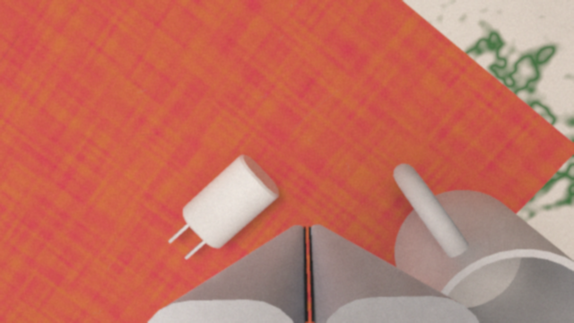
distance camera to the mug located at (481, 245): 0.201 m
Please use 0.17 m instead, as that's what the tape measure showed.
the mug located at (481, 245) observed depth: 0.17 m
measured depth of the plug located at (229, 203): 0.218 m
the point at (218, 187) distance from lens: 0.218 m
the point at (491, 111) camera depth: 0.222 m
